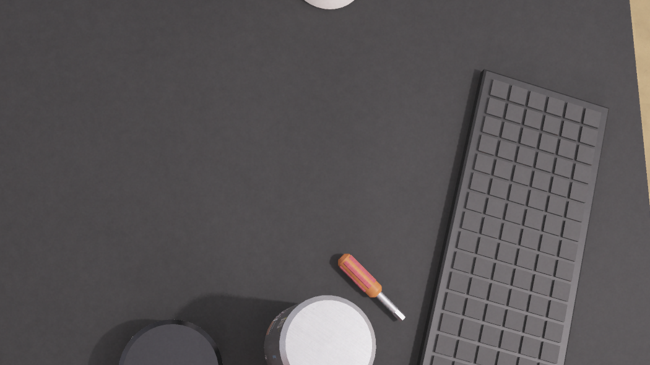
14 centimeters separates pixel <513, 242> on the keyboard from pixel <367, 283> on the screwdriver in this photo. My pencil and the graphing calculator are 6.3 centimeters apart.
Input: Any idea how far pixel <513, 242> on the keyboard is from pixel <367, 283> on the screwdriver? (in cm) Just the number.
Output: 14
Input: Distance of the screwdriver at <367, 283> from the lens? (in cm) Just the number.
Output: 73.2
